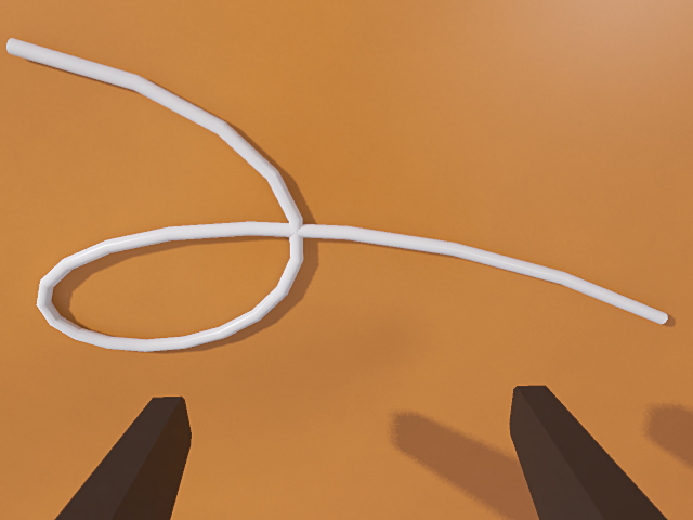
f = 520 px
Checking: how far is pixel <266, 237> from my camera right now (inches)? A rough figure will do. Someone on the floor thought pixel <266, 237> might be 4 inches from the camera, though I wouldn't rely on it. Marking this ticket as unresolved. 6
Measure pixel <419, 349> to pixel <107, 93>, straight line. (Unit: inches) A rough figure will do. 4
